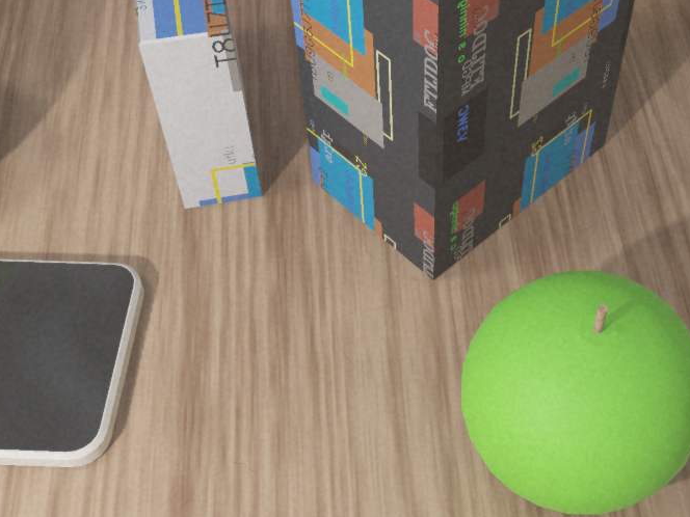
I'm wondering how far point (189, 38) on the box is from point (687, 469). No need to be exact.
About 8 inches.

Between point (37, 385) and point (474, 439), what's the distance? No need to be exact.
About 6 inches.

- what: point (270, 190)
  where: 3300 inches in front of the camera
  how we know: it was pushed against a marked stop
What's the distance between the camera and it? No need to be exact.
It looks closer to 16 inches, so I'd double-check that 3300 inches.

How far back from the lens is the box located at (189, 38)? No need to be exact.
About 13 inches.

